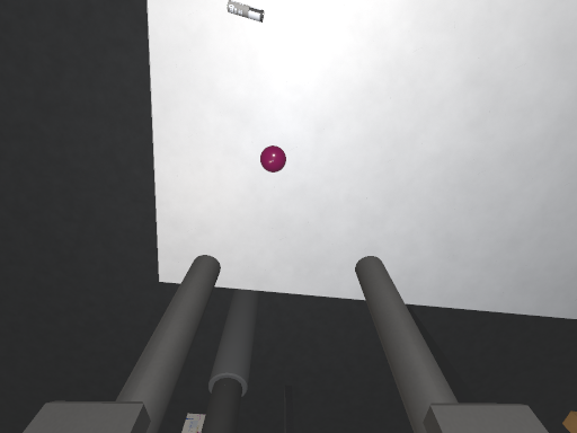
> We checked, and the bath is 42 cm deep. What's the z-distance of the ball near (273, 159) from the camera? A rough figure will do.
40 cm
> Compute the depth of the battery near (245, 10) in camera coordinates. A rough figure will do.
36 cm
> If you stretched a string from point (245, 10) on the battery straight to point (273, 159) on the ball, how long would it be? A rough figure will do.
21 cm
